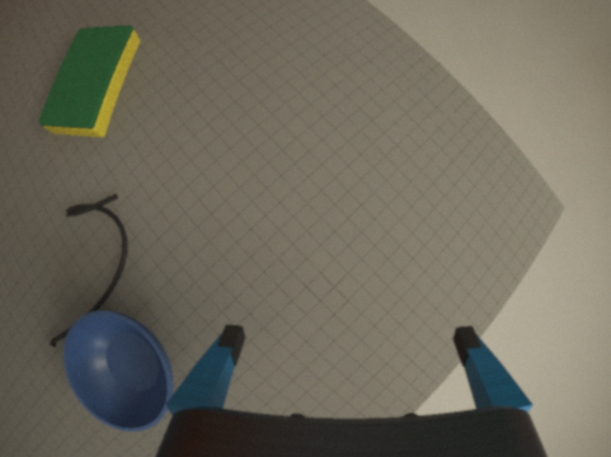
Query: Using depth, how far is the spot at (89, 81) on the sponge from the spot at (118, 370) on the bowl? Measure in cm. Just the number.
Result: 24.1
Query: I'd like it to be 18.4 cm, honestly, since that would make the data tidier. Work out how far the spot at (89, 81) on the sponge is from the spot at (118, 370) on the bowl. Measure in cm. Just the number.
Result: 24.1
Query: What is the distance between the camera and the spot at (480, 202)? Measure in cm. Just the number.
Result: 26.2
